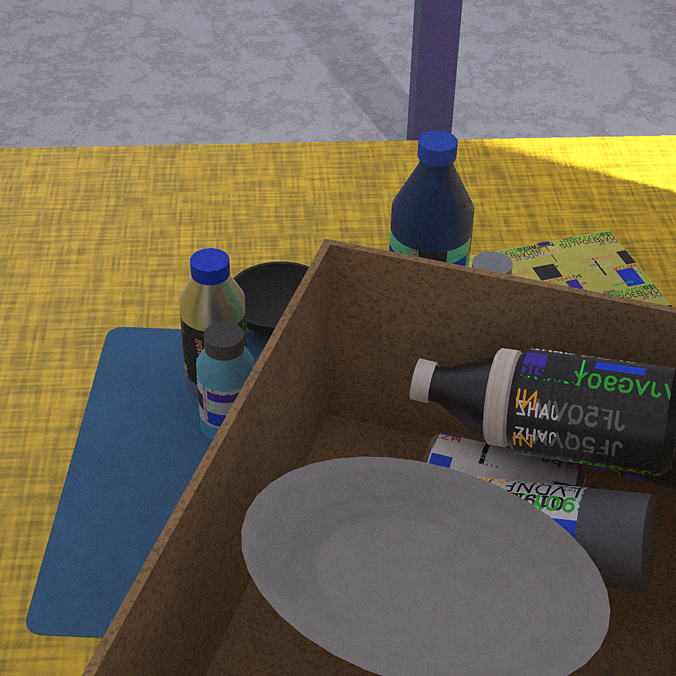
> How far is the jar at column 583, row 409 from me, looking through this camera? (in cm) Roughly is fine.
Roughly 78 centimetres from the viewpoint.
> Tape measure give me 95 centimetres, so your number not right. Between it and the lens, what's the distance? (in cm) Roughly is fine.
That's given as 95 centimetres.
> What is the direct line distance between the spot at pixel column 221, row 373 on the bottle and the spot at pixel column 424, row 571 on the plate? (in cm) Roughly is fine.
Straight line: 34 centimetres.
